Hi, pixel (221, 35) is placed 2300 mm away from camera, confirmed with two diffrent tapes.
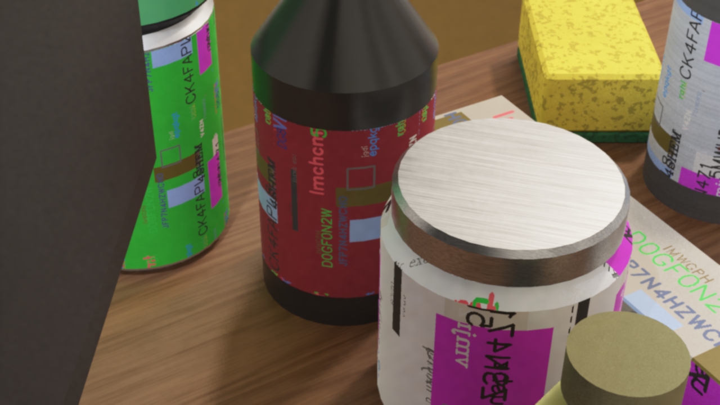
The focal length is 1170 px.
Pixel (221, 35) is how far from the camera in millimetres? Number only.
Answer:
2300
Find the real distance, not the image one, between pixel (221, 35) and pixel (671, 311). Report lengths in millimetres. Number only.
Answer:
1999
